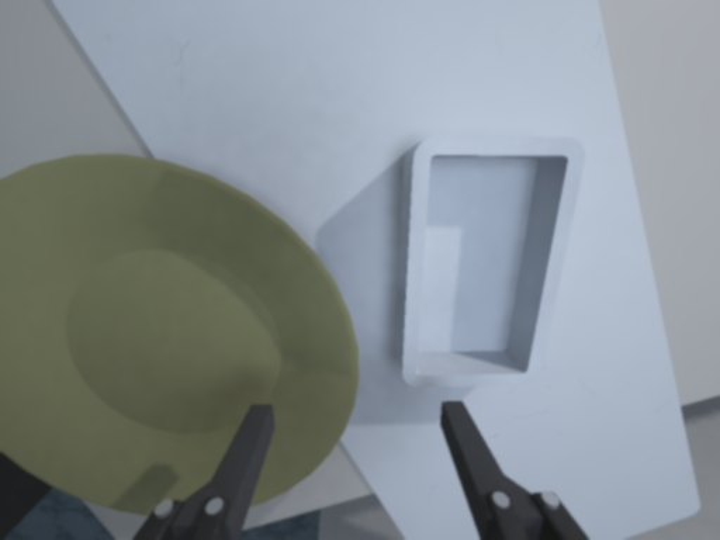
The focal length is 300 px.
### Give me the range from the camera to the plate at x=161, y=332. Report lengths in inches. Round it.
About 7in from the camera.

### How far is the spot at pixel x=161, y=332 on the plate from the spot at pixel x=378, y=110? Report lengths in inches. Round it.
My estimate is 7in.

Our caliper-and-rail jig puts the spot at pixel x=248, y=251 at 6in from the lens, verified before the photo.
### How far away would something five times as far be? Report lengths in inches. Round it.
Going by the figure you gave, it's 30in.

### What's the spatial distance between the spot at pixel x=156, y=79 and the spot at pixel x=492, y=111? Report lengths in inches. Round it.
I get 6in.

